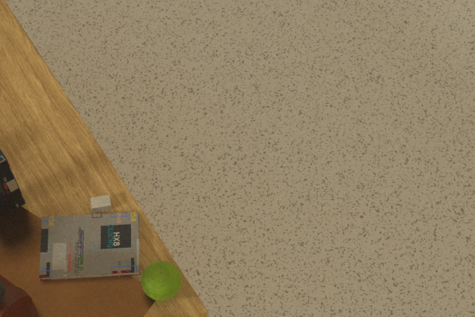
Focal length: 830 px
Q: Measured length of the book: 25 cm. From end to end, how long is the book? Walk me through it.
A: True size = 25.0 cm (as stated)
So the length is 25.0 cm.
